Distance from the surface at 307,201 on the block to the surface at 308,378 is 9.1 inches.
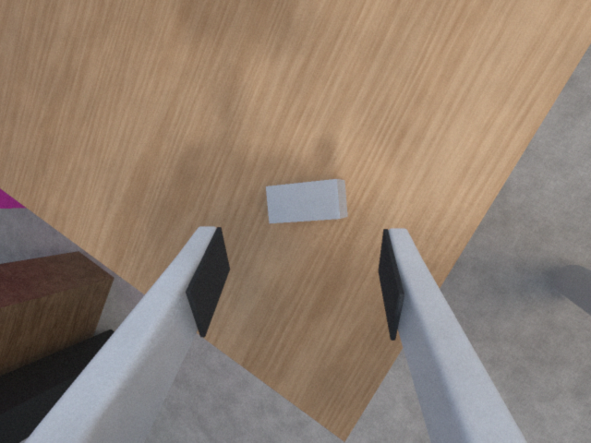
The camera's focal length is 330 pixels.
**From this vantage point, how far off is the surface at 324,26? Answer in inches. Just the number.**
14.8

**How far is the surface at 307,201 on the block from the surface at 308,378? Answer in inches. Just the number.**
9.1

